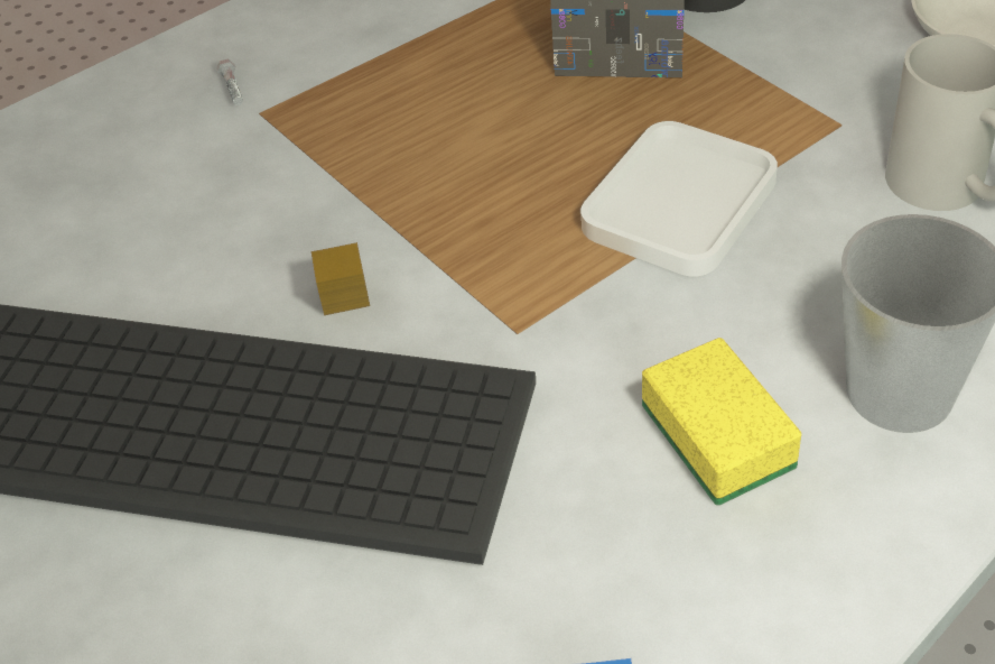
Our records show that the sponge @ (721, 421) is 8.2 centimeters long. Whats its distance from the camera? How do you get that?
Physical size ≈ 8.2 cm (given)
Endpoints: (676, 357), (768, 481)
Size in the image = √((768 − 676)² + (481 − 357)²) = 154 px
Focal length ≈ 1300 px
Depth = focal length × physical size ÷ size in the image = 1300 × 8.2 ÷ 154 = 69.2 cm
